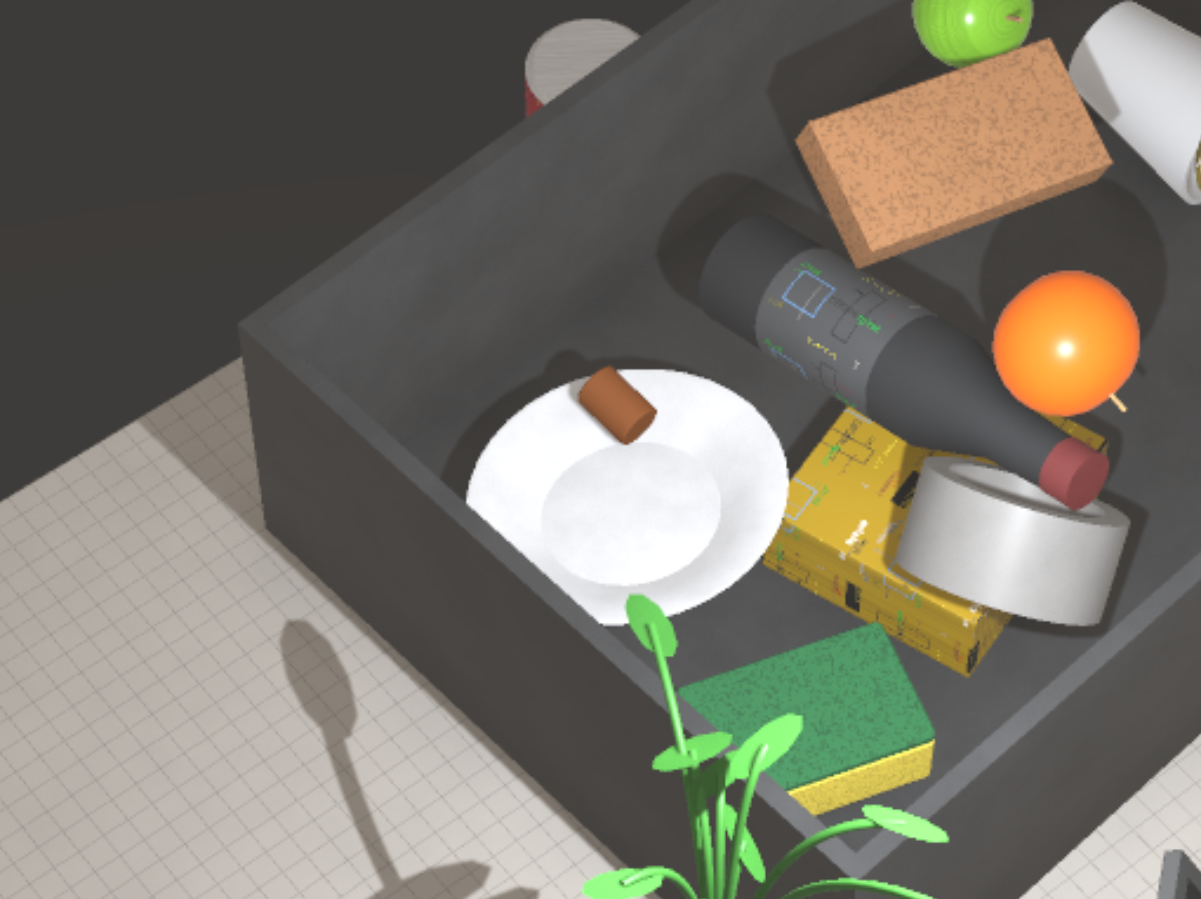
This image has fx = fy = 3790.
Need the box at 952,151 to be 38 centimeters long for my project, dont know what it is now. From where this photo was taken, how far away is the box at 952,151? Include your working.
Real size ≈ 14.4 cm
Endpoints: (824, 198), (1083, 103)
Apparent size = sqrt((1083 - 824)^2 + (198 - 103)^2) = 276 px
Distance = focal length * real size / apparent size = 3790 * 14.4 / 276 = 197.7 cm
